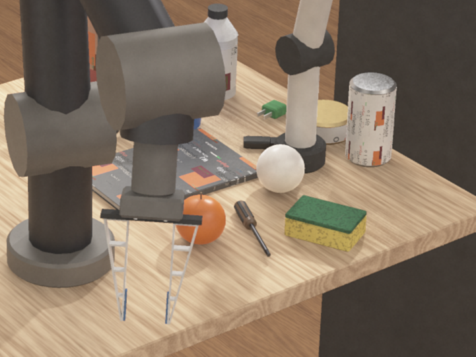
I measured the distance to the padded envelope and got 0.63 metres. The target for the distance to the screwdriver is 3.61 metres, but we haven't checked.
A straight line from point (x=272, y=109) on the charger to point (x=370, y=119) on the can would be 0.21 metres long.
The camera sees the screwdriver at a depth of 2.71 metres.
